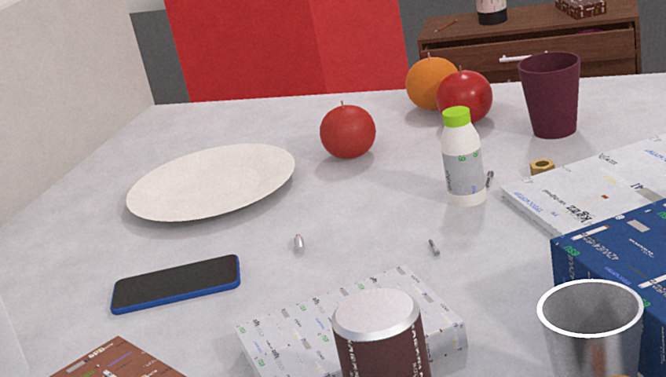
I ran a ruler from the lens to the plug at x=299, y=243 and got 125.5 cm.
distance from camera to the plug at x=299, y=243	125.5 cm
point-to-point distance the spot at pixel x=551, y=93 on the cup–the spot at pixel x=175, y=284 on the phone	61.4 cm
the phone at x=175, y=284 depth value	122.2 cm
